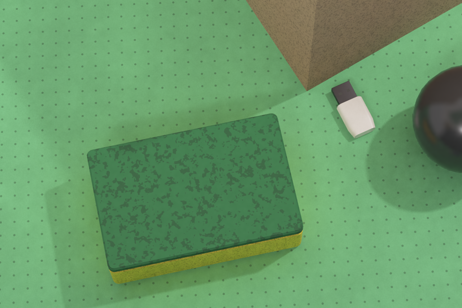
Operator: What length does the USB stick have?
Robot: 3.5 cm
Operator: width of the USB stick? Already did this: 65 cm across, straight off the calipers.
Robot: About 1.6 cm, going by the photo. Is 65 cm a typo?
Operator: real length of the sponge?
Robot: 11.3 cm
